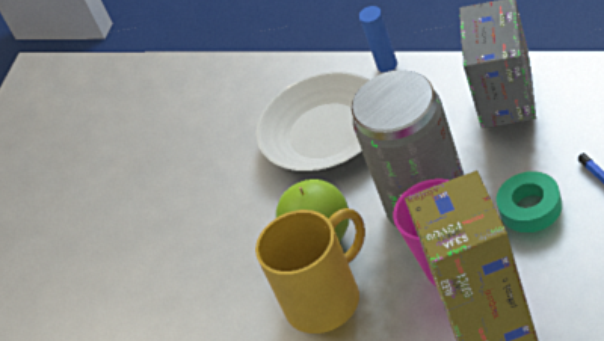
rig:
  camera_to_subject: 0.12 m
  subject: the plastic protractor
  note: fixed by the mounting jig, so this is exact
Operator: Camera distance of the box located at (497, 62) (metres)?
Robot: ~1.54 m
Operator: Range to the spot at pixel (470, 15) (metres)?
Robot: ~1.59 m
